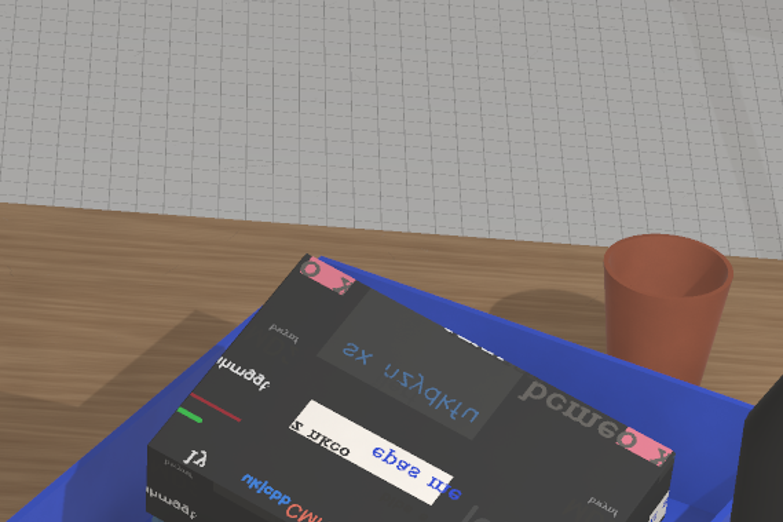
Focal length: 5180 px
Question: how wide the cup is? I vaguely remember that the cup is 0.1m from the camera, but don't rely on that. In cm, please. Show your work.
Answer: Depth ~ 289.0 cm
Edge pixels: (604, 284), (718, 319)
Apparent size = sqrt((718 - 604)**2 + (319 - 284)**2) = 119 px
True size = depth * apparent size / focal length = 289.0 * 119 / 5180 = 6.6 cm
